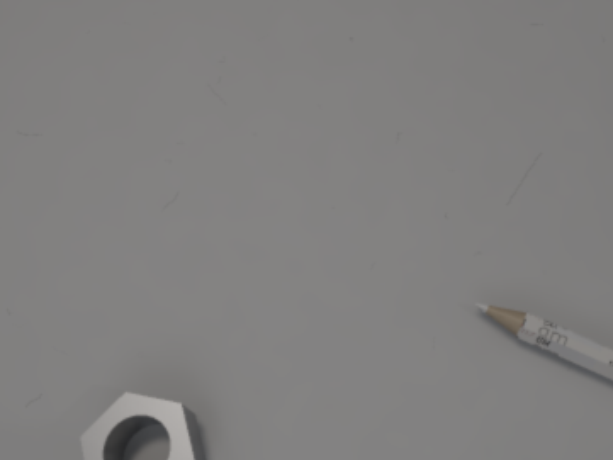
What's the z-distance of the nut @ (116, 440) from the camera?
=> 20.1 centimeters
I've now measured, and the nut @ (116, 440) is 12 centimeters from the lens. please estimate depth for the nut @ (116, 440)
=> 12 centimeters
